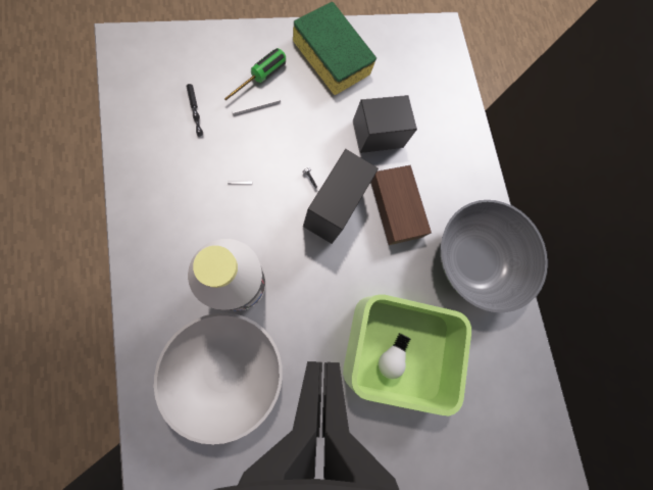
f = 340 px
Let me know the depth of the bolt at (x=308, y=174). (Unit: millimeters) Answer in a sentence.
It's roughly 438 mm from the lens.

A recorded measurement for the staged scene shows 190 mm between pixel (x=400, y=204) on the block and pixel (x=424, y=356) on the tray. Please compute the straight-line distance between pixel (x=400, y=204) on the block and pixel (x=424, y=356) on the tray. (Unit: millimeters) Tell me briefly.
From what you told me, 190 mm.

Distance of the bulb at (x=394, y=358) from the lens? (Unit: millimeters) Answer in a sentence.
It's 385 mm away.

